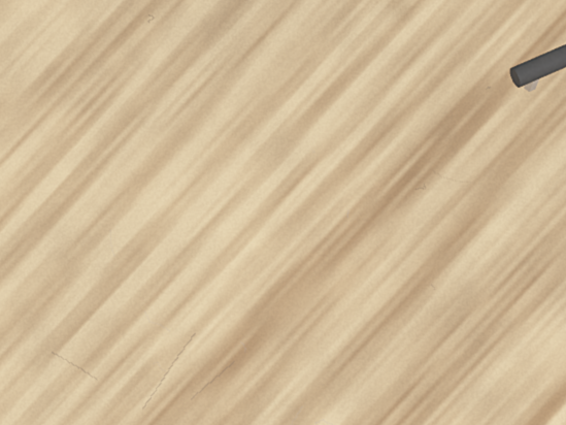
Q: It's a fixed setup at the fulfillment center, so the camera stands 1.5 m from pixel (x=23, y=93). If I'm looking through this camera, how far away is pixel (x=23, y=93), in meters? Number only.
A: 1.5
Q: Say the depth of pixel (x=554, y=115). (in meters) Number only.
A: 1.5
